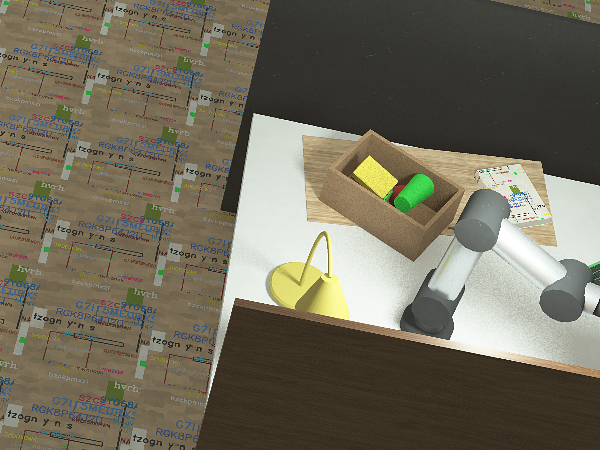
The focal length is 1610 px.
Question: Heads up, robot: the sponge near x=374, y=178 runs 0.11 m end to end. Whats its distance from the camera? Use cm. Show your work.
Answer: Physical size = 11.0 cm, as given
Endpoints: (359, 165), (389, 192)
Size in the image = √((389 − 359)² + (192 − 165)²) = 40 px
Distance from the camera = focal length × physical size / size in the image = 1610 × 11.0 / 40 = 442.8 cm
